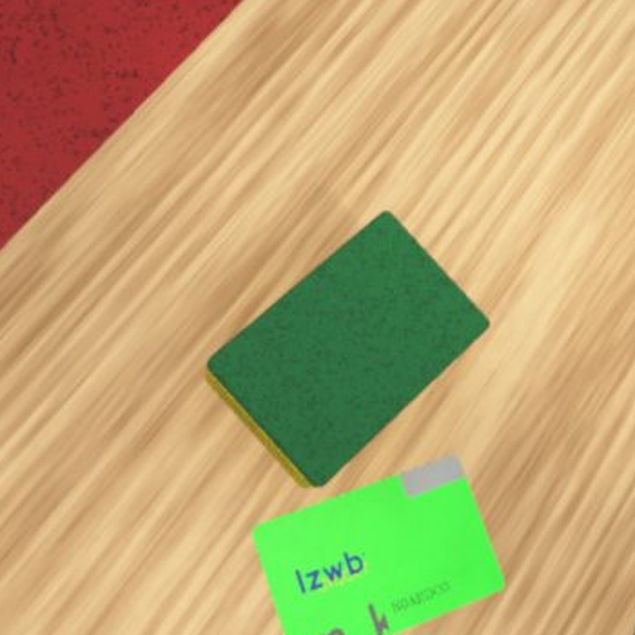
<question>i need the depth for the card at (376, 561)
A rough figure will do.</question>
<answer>24 cm</answer>
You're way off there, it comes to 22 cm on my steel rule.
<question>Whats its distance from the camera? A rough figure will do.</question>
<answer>22 cm</answer>
